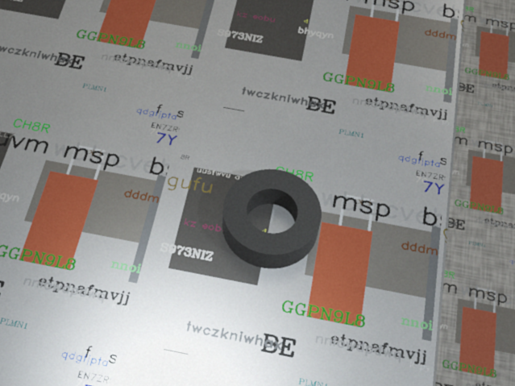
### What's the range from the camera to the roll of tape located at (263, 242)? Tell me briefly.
The camera is 59.4 centimeters from the roll of tape located at (263, 242).

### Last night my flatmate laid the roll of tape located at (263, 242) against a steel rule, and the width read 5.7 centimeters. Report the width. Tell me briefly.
5.7 centimeters

